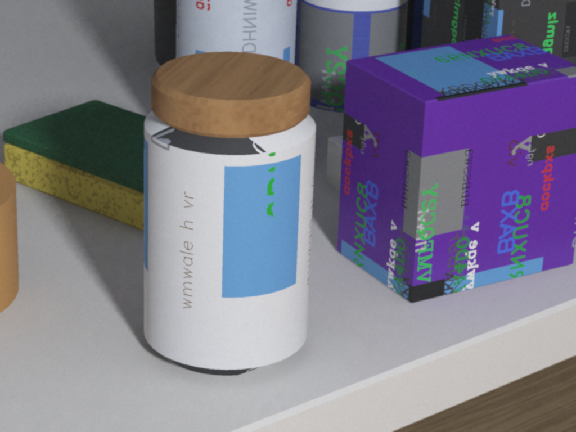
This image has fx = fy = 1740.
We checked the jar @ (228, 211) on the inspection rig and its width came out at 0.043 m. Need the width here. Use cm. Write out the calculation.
True span = 4.3 cm (your figure)
Answer: 4.3 cm
